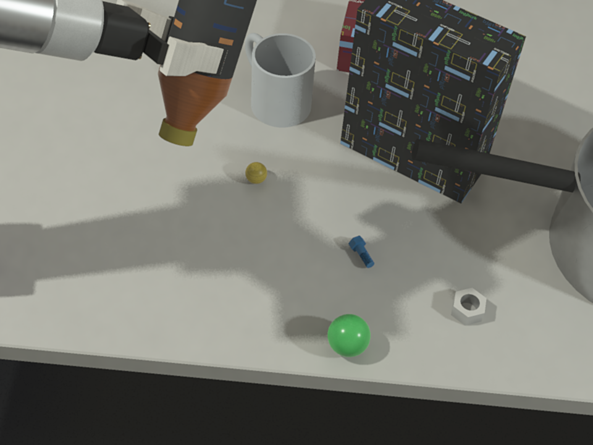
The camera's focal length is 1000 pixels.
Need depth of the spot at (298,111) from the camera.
117 centimeters
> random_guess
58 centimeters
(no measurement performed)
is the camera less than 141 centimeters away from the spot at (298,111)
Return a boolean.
true
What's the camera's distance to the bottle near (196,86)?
79 centimeters
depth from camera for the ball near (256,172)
111 centimeters
